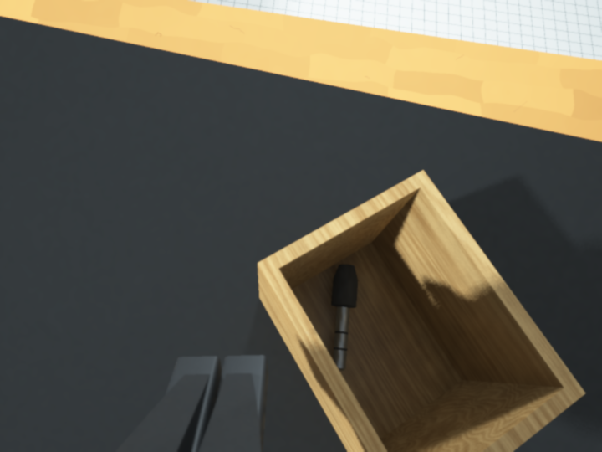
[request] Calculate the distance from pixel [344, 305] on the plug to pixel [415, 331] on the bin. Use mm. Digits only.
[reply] 40
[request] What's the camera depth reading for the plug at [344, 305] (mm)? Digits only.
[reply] 207
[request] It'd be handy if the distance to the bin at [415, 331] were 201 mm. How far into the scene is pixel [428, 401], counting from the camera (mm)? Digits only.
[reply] 205
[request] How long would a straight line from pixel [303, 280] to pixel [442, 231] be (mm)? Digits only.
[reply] 77
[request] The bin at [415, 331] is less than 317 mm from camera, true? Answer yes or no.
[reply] yes
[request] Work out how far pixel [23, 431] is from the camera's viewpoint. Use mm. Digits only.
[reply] 190
